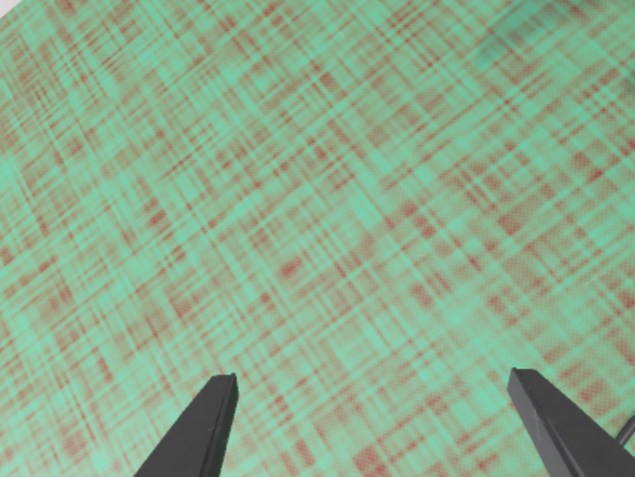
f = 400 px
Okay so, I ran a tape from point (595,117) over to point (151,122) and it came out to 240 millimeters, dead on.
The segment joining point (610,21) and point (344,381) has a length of 218 millimeters.
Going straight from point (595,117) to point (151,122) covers 240 millimeters.
